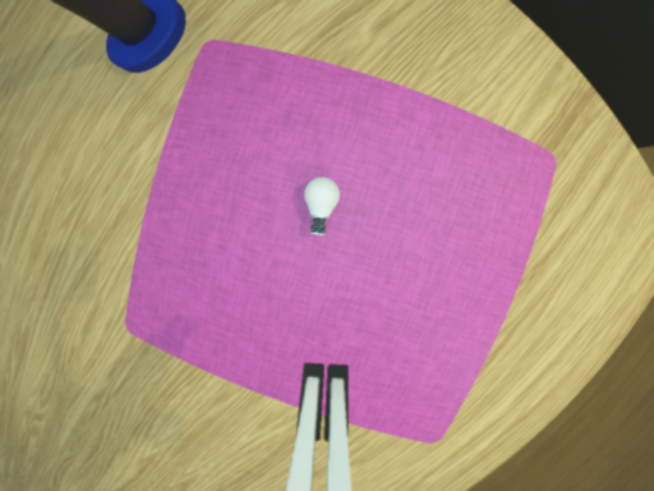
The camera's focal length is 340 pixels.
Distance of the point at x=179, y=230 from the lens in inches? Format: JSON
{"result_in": 11.2}
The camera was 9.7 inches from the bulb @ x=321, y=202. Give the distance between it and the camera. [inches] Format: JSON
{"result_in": 9.7}
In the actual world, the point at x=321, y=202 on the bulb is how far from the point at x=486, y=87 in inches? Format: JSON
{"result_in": 7}
